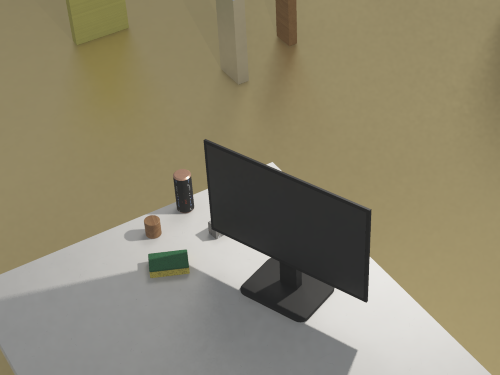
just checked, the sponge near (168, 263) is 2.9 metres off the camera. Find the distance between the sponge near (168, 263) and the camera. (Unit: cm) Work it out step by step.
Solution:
Distance from the camera ≈ 290.0 cm, as given
Answer: 290.0 cm
